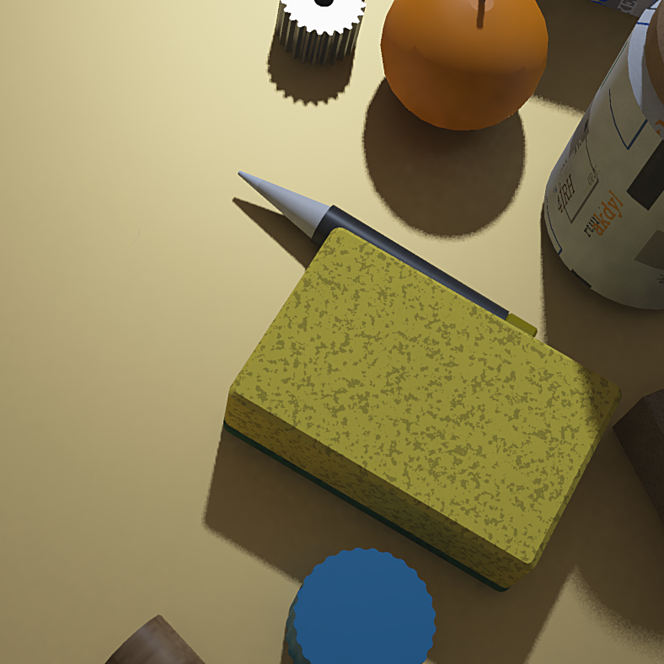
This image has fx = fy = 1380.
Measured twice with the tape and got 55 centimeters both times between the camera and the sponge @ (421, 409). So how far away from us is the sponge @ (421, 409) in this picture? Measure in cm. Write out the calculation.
Depth = 55.0 cm (as stated)
There's nothing to calculate: the depth is 55.0 cm.
